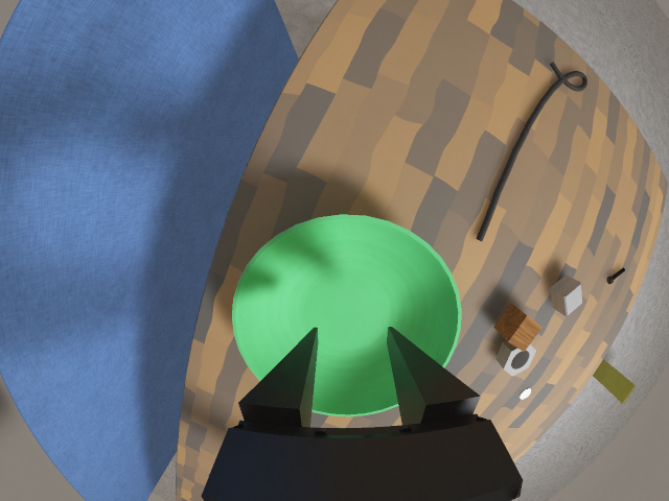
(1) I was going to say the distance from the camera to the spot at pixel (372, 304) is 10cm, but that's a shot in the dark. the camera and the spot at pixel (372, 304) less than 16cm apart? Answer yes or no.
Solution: No.
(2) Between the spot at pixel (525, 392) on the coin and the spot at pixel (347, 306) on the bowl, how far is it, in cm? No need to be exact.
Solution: 28cm.
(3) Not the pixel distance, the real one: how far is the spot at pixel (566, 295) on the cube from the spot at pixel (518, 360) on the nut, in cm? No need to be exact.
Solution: 9cm.
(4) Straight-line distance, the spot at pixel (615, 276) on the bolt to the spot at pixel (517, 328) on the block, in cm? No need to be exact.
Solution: 20cm.
